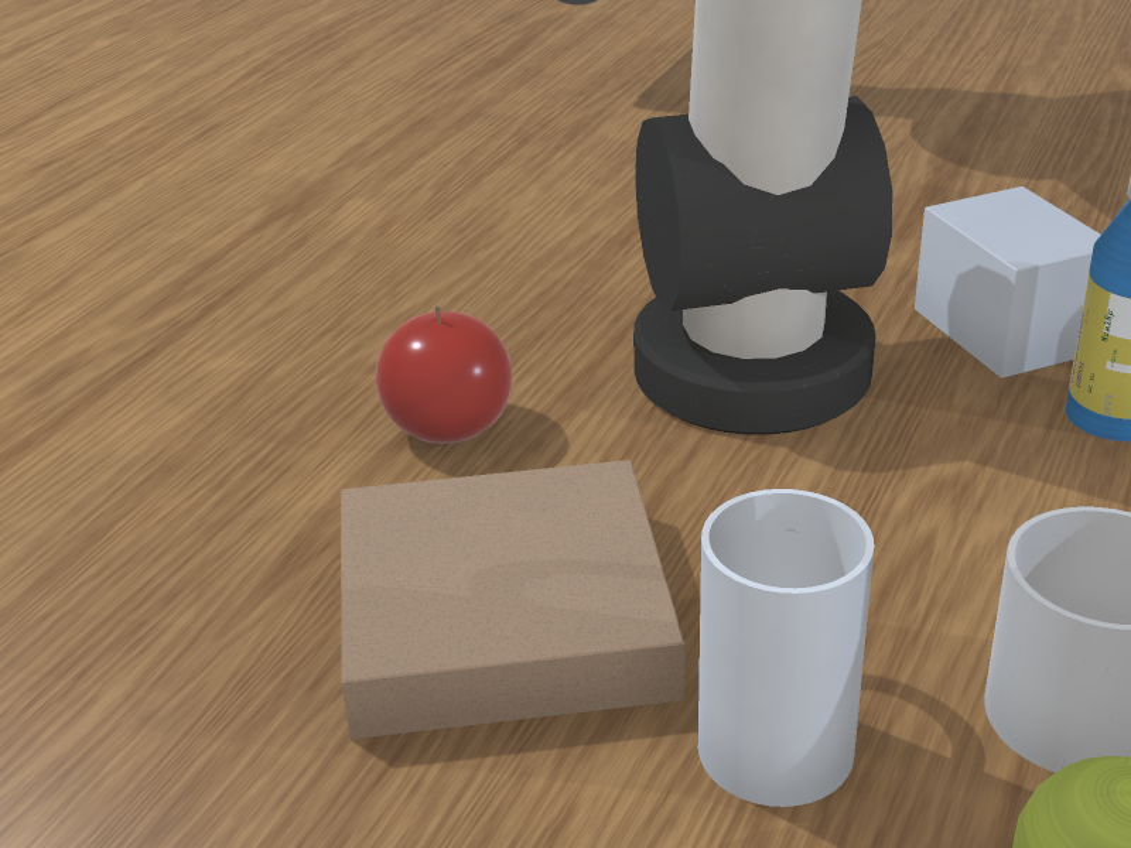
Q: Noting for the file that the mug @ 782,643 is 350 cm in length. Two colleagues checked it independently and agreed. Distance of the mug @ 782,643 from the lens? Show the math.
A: 350 cm can't be right, so I'll go by the picture.
Actual size ≈ 13.2 cm
Edges: (781, 806), (788, 489)
Size in pixels = sqrt((788 - 781)^2 + (806 - 489)^2) = 317 px
Focal length ≈ 1510 px
Distance = focal length * actual size / size in pixels = 1510 * 13.2 / 317 = 62.9 cm
